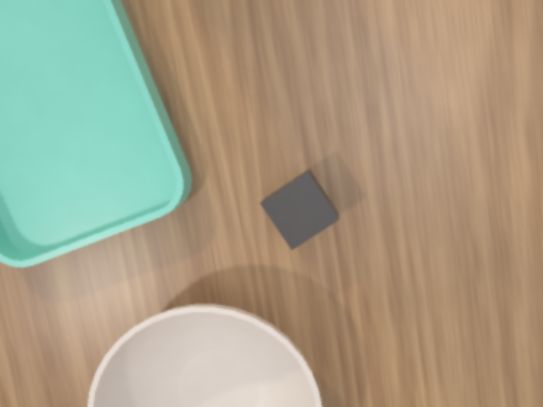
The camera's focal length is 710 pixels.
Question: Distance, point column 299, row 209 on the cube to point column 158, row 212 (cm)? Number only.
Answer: 8.1

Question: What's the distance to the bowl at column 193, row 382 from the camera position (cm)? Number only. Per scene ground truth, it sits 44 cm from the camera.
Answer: 44

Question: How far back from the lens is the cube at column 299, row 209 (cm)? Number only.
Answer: 39.5

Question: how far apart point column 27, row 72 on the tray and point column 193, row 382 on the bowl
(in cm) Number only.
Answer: 20.7

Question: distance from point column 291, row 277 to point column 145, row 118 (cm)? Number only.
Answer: 12.7

